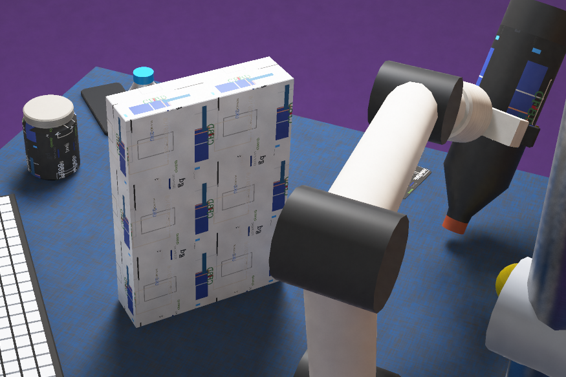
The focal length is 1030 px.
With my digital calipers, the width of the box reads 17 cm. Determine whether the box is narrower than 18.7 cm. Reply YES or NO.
YES
